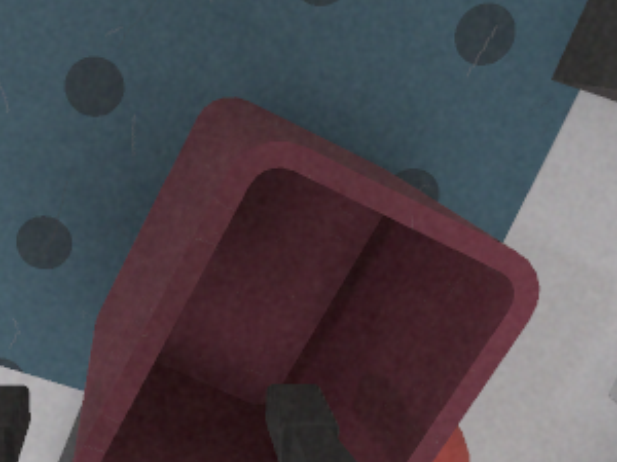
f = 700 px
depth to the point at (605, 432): 27 centimeters.
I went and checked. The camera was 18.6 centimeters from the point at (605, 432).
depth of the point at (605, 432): 18.6 centimeters.
